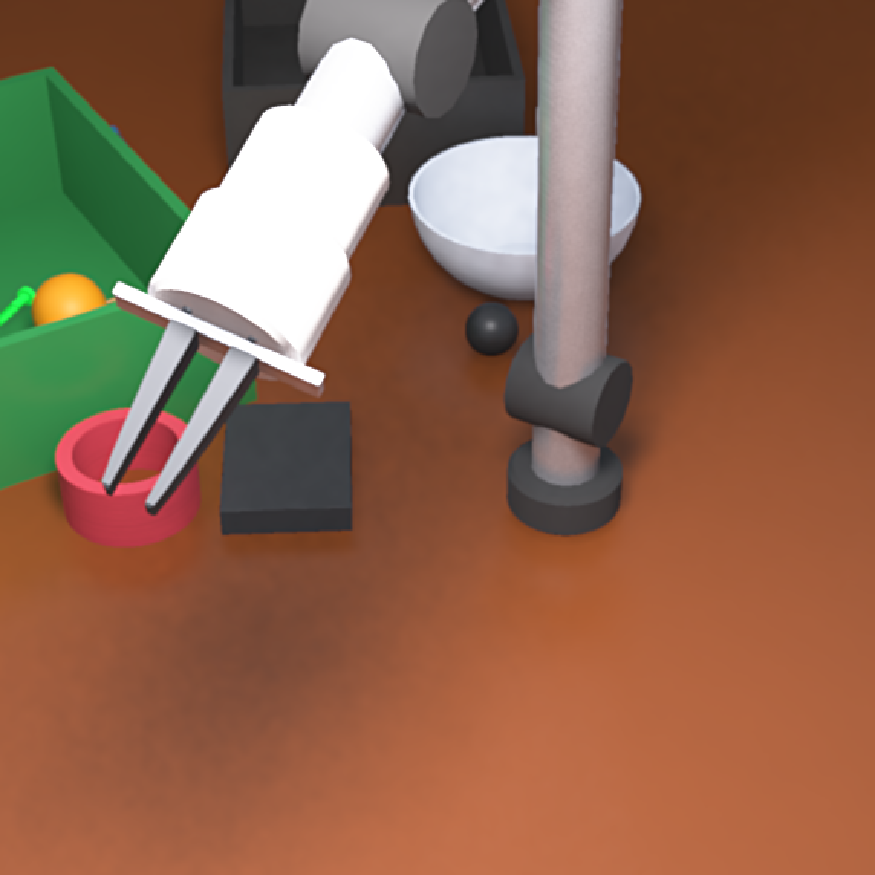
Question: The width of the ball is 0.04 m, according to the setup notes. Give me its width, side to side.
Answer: 0.04 m

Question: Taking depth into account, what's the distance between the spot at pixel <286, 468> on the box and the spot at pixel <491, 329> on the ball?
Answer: It comes to 0.21 m.

